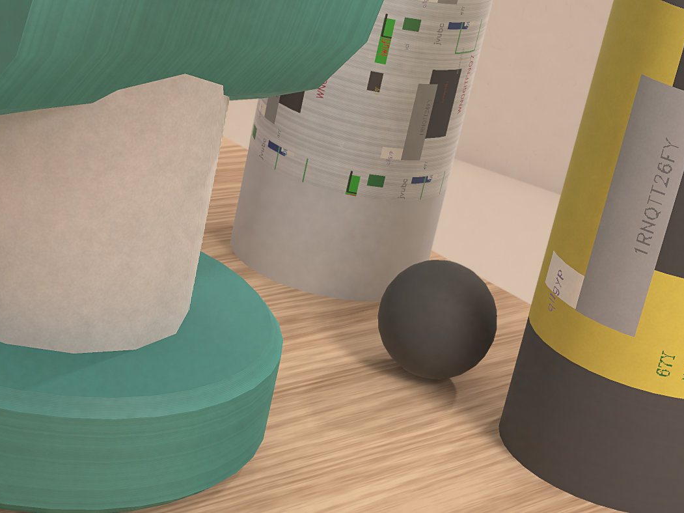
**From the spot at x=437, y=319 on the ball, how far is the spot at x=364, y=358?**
About 3.9 cm, straight-line.

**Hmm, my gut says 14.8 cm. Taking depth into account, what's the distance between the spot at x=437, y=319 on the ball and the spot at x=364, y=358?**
I'd say 3.9 cm.

